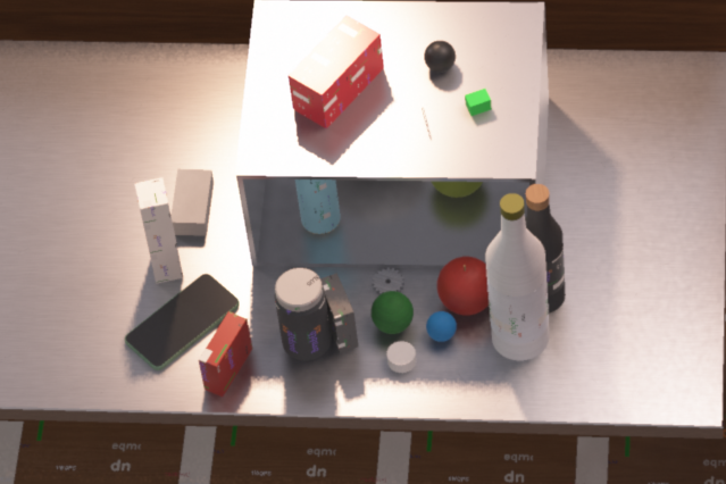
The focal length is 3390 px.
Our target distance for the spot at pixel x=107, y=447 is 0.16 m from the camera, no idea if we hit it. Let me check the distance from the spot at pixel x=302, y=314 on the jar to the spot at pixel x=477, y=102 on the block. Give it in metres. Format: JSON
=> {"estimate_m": 0.36}
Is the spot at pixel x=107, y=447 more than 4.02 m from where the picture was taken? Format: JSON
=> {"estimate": true}
